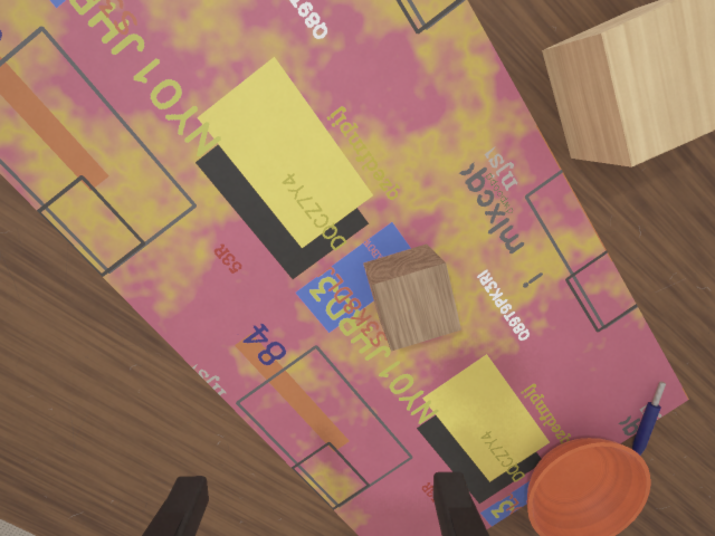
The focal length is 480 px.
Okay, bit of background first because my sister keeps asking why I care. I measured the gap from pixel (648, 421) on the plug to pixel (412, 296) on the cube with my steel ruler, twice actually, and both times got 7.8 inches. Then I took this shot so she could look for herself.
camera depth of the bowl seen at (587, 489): 12.8 inches
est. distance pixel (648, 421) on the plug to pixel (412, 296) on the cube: 7.8 inches
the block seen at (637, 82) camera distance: 7.9 inches
